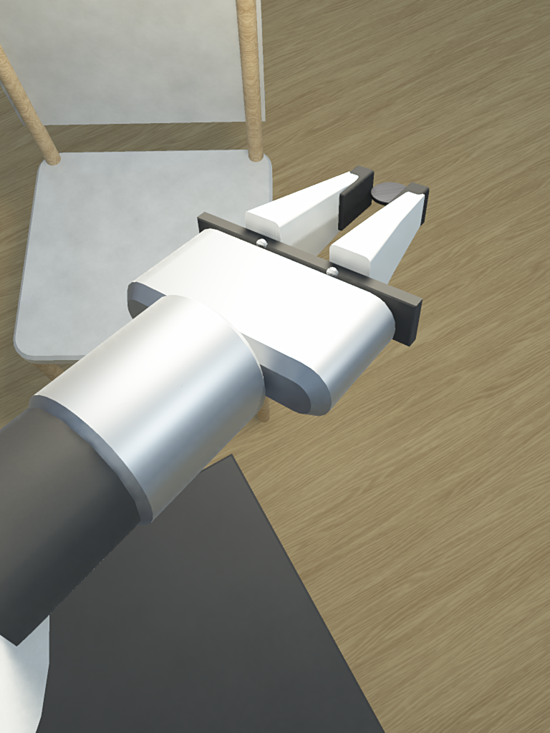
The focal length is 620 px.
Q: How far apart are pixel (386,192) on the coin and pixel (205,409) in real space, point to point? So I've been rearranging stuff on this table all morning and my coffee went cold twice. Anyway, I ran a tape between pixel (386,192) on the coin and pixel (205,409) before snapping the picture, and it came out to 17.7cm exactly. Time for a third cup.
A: 17.7cm
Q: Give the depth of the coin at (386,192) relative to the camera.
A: ~32.4cm
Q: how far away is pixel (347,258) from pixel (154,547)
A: ~40.3cm
